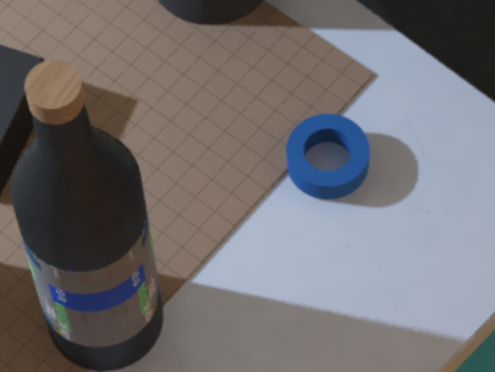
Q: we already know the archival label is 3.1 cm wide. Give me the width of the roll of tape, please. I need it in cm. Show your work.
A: Depth ≈ 137.1 cm
Edge pixels: (286, 156), (368, 156)
Span in pixels = 368 - 286 = 82 px
Focal length ≈ 2080 px
Actual span = depth · span in pixels / focal length = 137.1 · 82 / 2080 = 5.4 cm
